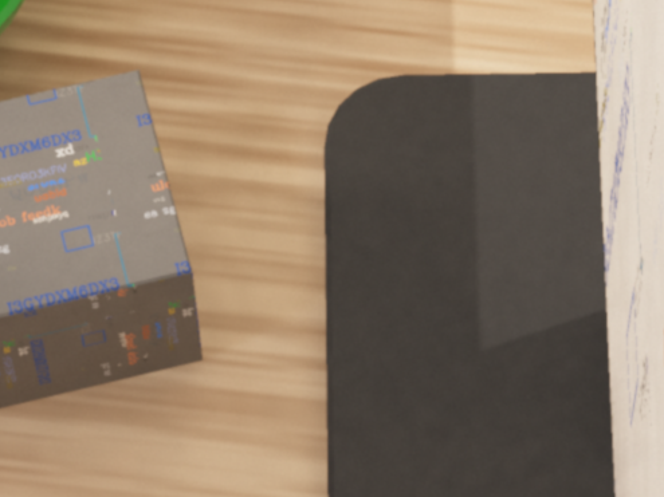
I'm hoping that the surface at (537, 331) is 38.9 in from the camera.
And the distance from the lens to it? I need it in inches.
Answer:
44.8 in.
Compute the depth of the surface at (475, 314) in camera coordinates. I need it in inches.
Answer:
44.9 in.
